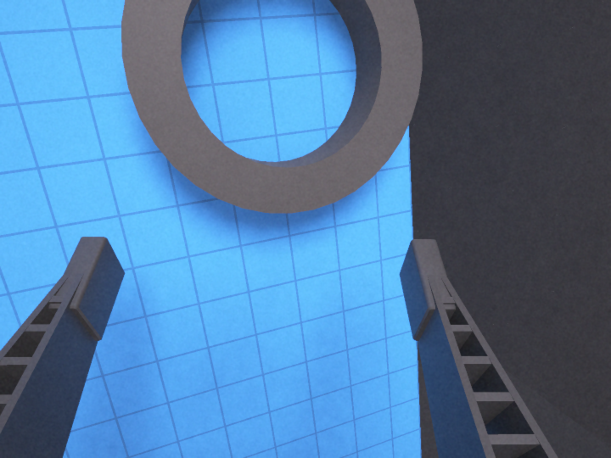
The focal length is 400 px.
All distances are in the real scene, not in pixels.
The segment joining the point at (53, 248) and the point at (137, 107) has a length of 7.1 centimetres.
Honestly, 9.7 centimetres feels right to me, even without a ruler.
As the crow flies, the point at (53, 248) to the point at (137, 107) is 7.1 centimetres.
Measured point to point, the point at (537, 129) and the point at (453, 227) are 18.9 centimetres apart.
